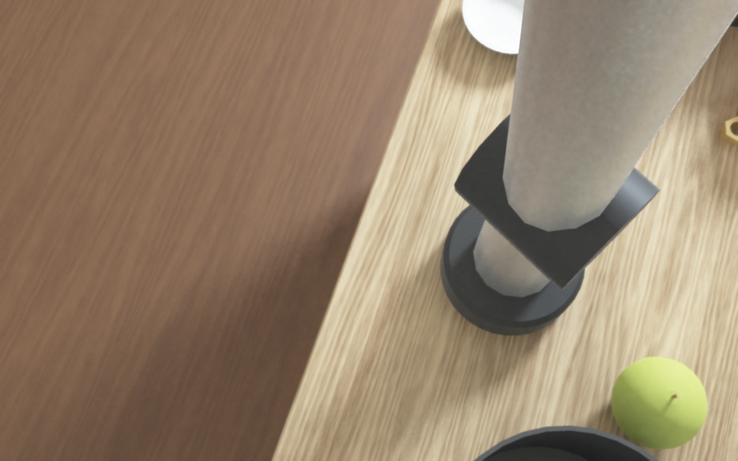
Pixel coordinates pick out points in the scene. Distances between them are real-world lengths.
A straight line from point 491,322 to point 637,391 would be 4.2 inches long.
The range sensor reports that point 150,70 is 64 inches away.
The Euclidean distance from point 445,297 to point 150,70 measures 44.9 inches.
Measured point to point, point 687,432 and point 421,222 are 9.5 inches apart.
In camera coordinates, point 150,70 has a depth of 64 inches.
